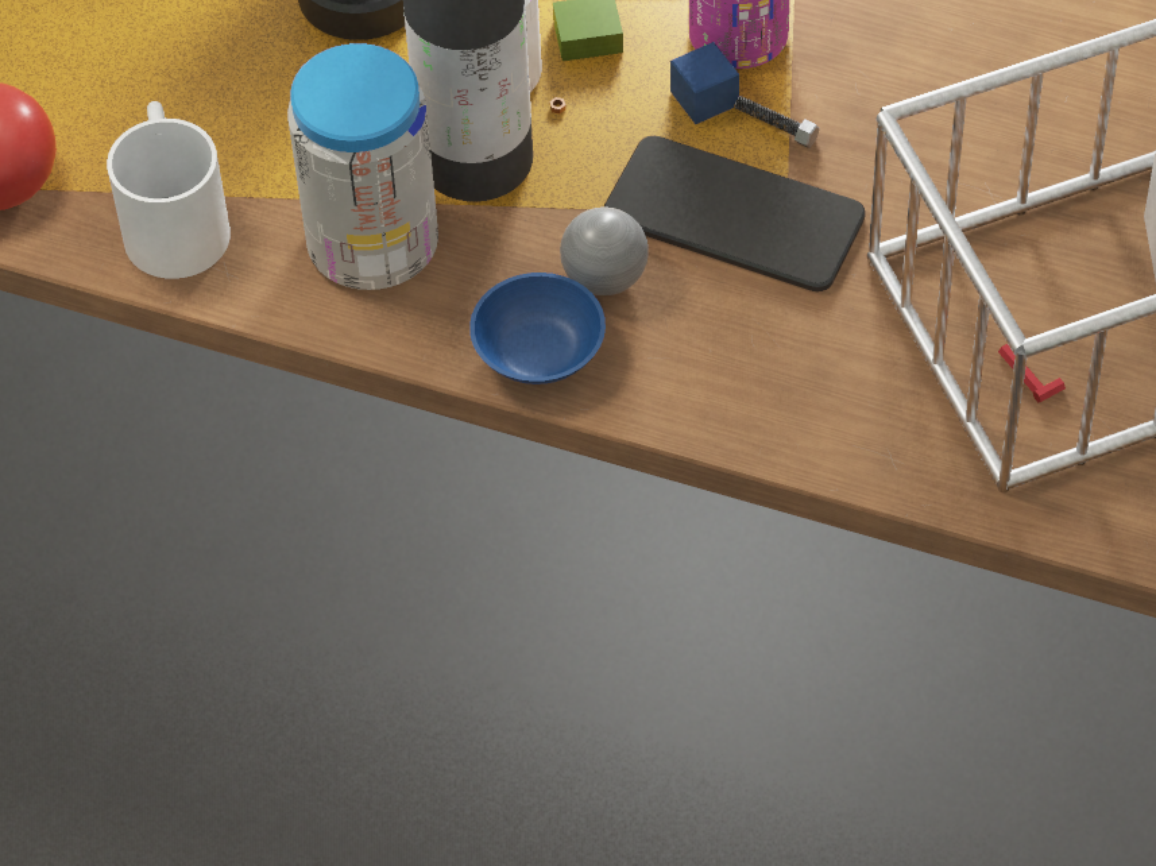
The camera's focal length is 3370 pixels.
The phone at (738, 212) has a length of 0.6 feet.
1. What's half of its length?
0.3 feet
